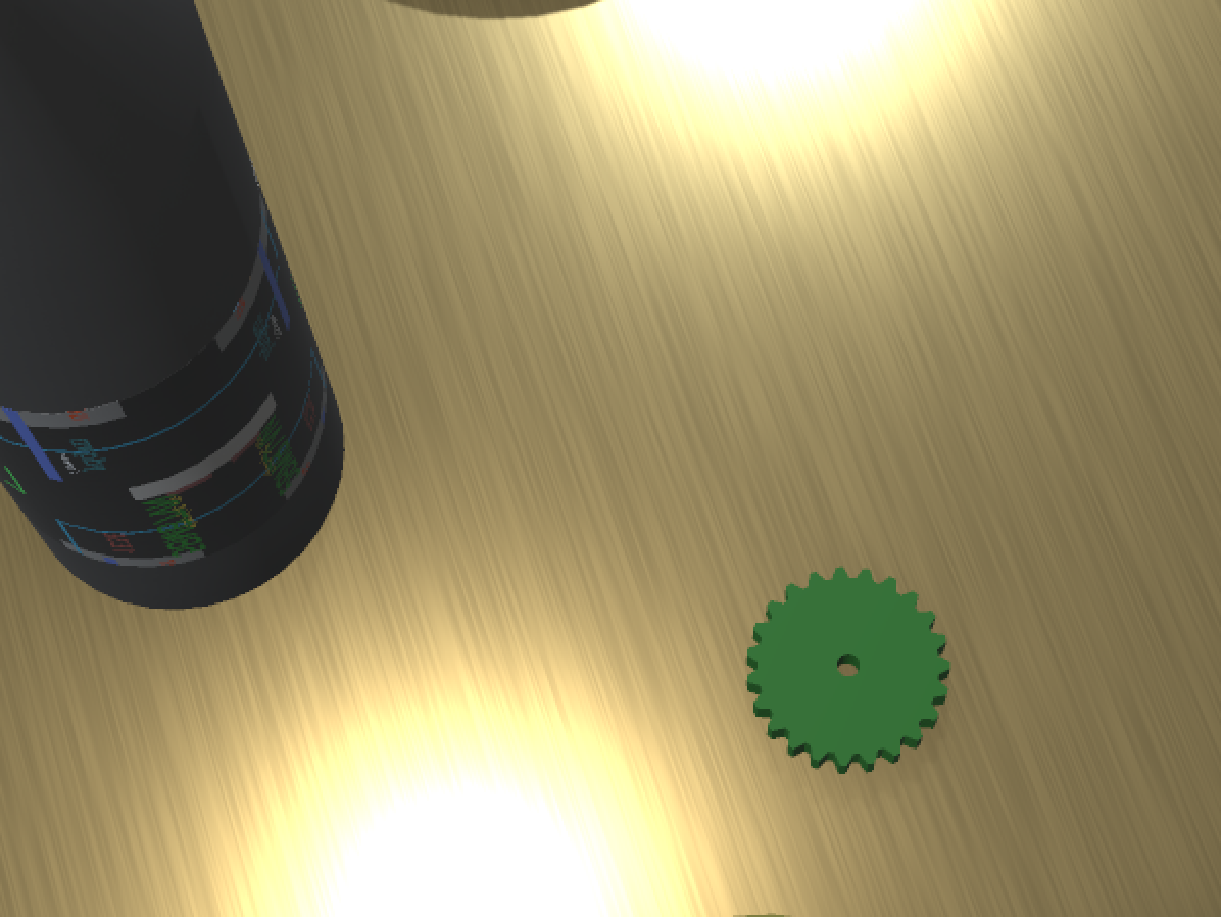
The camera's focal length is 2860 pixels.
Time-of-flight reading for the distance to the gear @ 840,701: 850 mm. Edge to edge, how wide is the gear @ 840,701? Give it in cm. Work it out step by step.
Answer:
Depth ≈ 85.0 cm (given)
Endpoints: (754, 670), (948, 670)
Size in pixels = 948 − 754 = 194 px
Physical size = depth × size in pixels / focal length = 85.0 × 194 / 2860 = 5.8 cm
